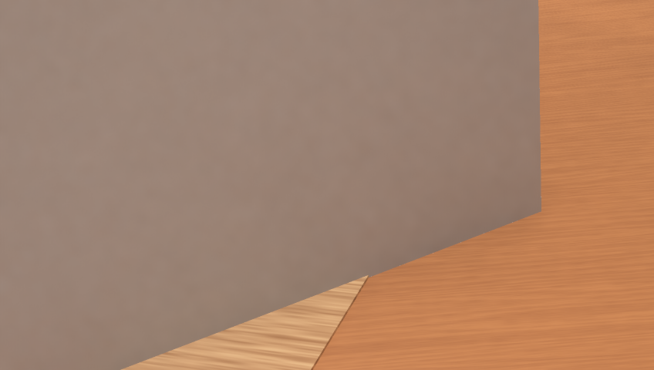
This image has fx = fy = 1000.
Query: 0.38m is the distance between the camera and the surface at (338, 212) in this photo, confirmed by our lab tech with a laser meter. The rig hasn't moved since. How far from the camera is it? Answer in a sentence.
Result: The distance from the camera to the surface at (338, 212) is 0.38m.
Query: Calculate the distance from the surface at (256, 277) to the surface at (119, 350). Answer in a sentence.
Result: The vector from the surface at (256, 277) to the surface at (119, 350) has a length of 0.056m.
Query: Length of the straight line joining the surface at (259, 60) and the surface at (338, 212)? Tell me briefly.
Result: Straight-line distance, the surface at (259, 60) to the surface at (338, 212): 0.071m.
